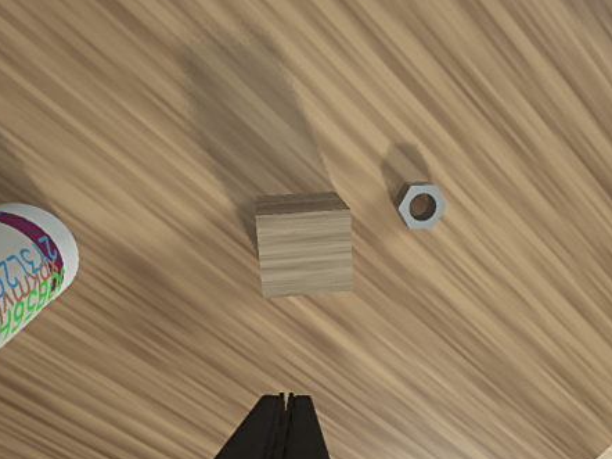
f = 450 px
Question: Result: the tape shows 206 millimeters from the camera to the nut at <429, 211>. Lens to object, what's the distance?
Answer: 206 millimeters

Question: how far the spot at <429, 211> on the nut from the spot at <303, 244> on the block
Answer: ~70 millimeters

